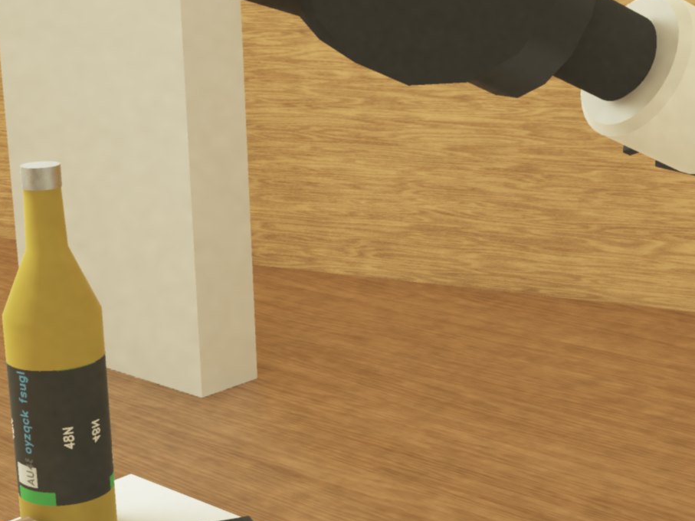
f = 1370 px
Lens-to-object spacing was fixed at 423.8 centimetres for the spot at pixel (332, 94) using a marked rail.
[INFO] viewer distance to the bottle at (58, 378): 103.5 centimetres.
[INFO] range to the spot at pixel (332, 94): 423.8 centimetres.
